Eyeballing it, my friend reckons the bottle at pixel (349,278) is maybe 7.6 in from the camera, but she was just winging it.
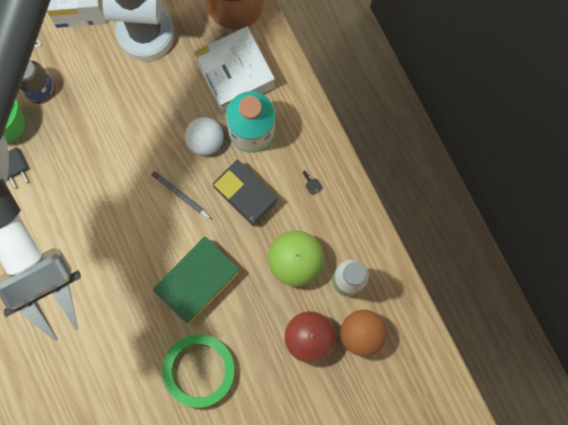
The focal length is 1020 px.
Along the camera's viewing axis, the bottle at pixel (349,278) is 54.5 in out.
